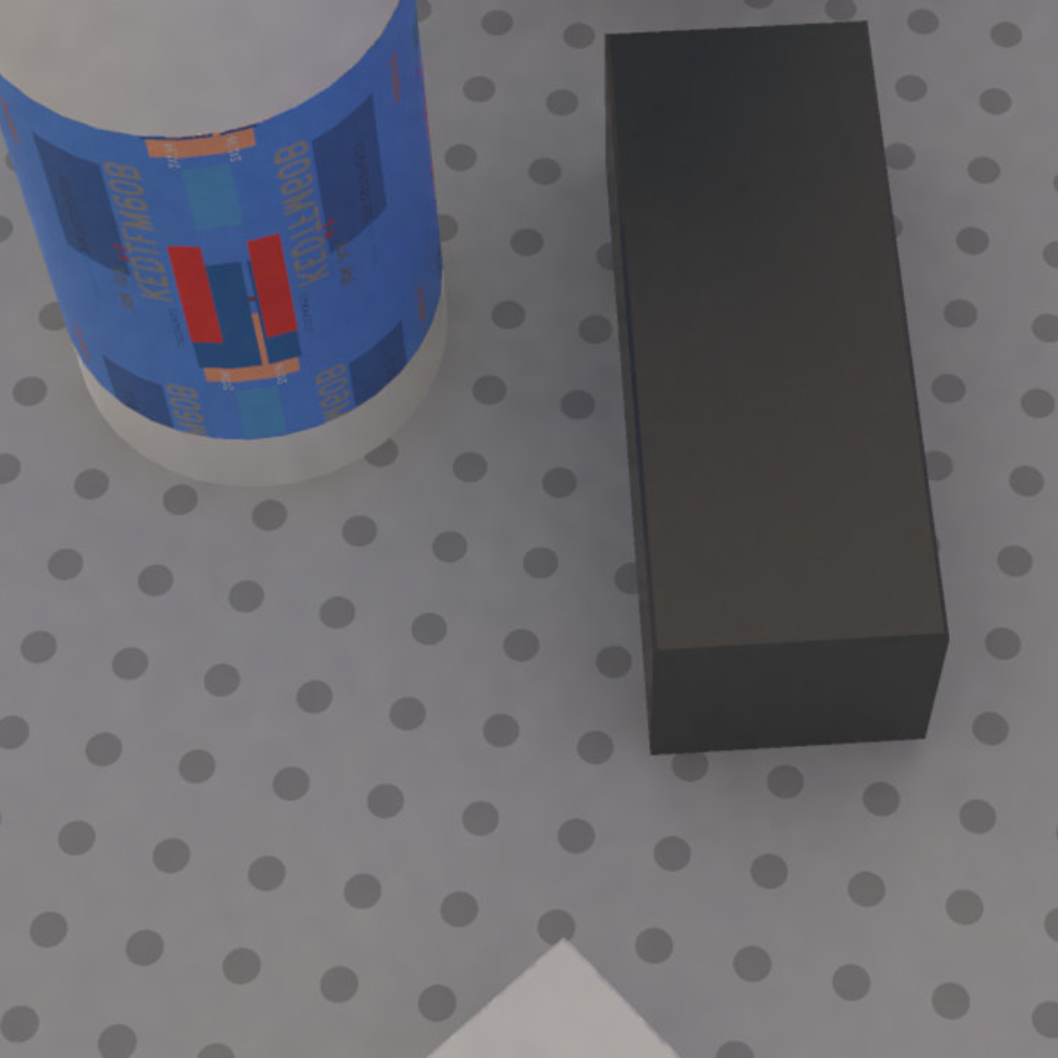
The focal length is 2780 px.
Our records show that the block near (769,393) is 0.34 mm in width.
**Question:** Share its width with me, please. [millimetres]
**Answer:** Roughly 42 mm. The 0.34 mm figure must have the wrong number or unit.

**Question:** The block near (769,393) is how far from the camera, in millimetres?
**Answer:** 398 mm.

